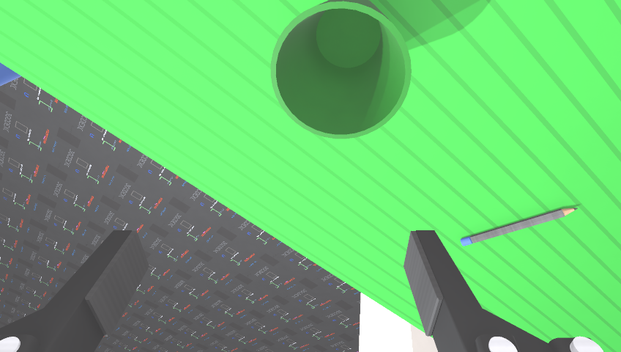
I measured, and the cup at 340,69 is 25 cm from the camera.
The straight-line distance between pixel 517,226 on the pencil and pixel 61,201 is 197 cm.
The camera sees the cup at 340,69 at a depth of 25 cm.
